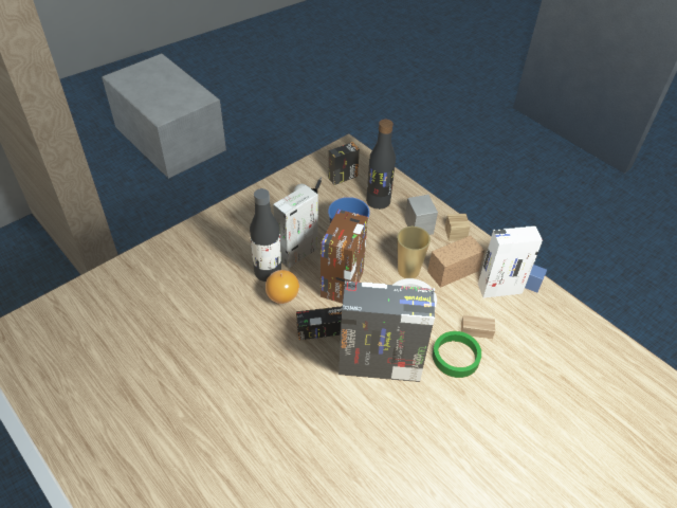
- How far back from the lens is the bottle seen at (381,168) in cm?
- 148.7 centimetres
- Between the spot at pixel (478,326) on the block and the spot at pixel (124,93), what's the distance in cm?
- 223.2 centimetres
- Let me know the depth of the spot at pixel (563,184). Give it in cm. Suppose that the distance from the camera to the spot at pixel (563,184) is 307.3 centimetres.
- 307.3 centimetres
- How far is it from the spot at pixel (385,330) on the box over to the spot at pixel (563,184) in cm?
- 220.2 centimetres
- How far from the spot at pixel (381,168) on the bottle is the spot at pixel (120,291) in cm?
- 63 centimetres
